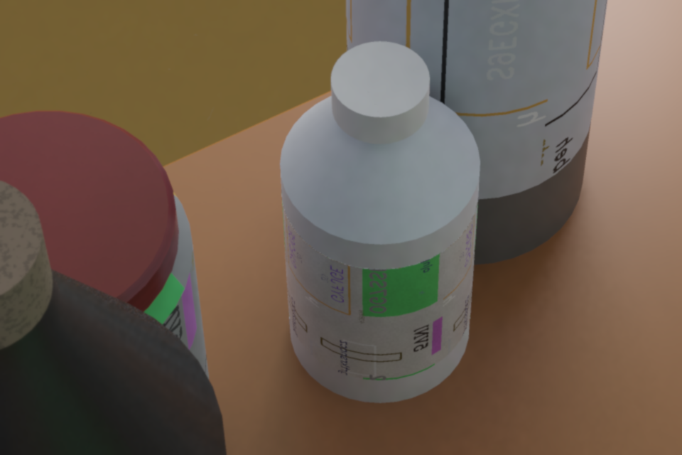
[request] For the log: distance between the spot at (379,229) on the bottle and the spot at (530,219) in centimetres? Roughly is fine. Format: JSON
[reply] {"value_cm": 11}
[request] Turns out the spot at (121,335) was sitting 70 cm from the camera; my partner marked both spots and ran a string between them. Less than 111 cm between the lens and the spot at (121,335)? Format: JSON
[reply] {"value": true}
